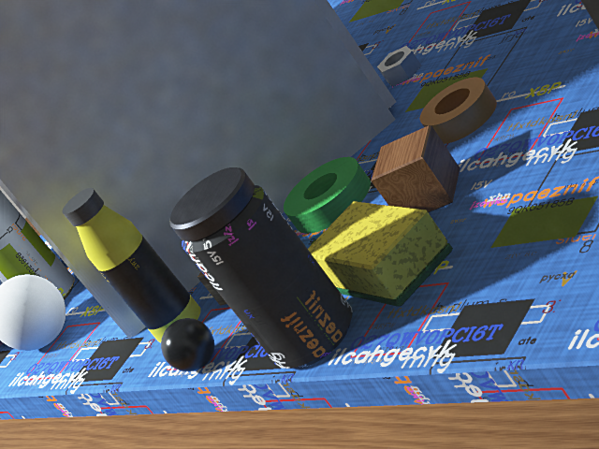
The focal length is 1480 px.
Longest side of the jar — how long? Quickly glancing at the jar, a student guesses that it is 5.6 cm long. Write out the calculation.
Depth ~ 100.3 cm
Endpoints: (197, 184), (326, 356)
Span in the image = sqrt((326 - 197)**2 + (356 - 184)**2) = 215 px
True span = depth * span in the image / focal length = 100.3 * 215 / 1480 = 14.6 cm
